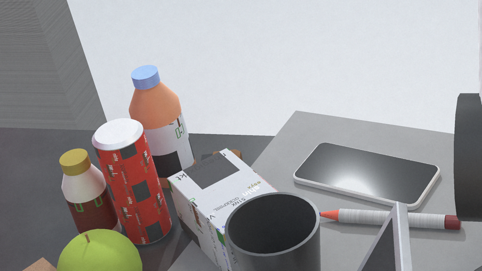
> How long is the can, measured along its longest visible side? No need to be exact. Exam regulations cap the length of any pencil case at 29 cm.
14 cm
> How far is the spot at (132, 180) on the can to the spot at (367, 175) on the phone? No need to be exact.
25 cm
